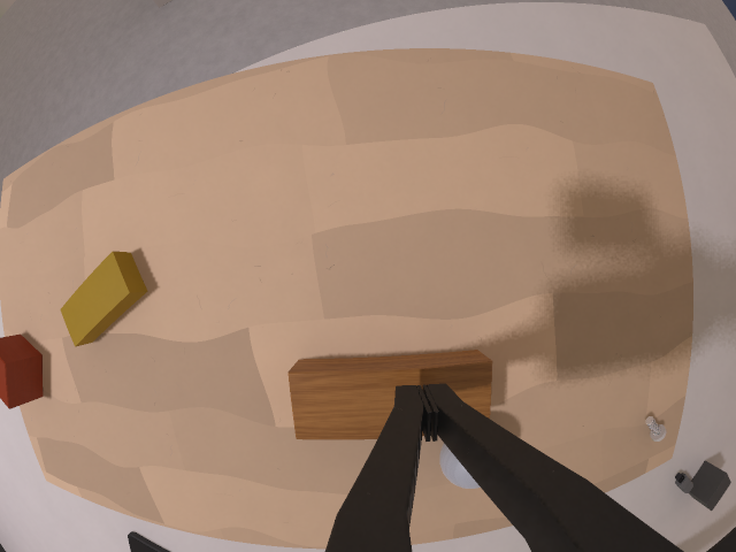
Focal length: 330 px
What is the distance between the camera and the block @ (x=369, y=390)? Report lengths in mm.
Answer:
159
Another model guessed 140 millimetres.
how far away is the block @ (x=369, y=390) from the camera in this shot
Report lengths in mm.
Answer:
159
